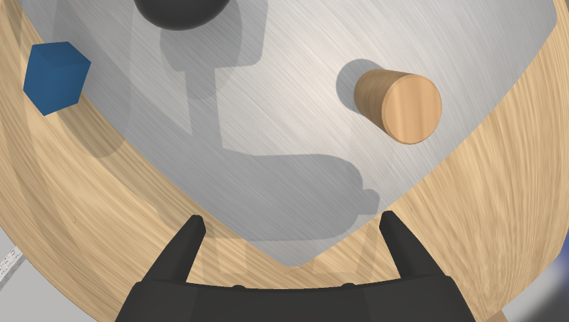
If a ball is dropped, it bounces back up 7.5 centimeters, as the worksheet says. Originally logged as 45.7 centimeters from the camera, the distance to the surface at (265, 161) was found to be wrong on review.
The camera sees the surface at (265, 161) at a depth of 12.3 centimeters.
